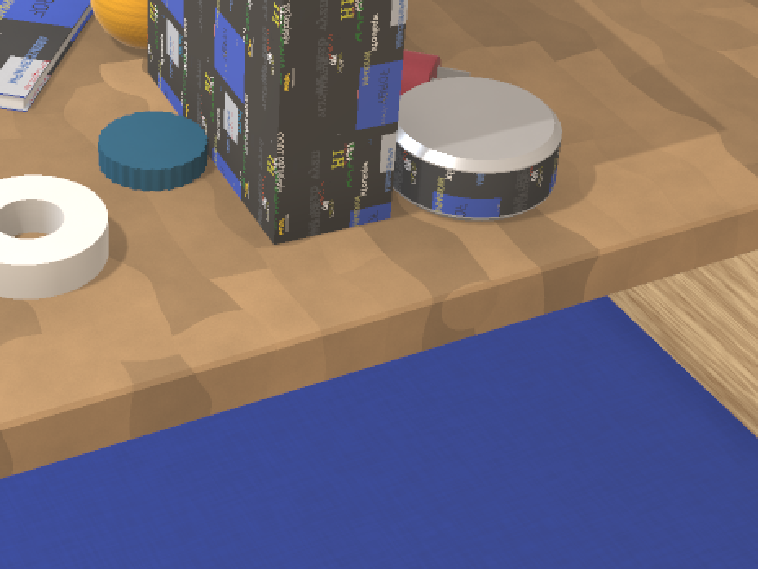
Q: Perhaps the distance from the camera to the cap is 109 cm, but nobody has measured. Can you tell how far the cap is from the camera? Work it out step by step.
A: Actual size ≈ 5.3 cm
Endpoints: (98, 151), (206, 151)
Size in the image = 206 − 98 = 108 px
Focal length ≈ 1830 px
Distance from the camera = focal length × actual size / size in the image = 1830 × 5.3 / 108 = 89.8 cm
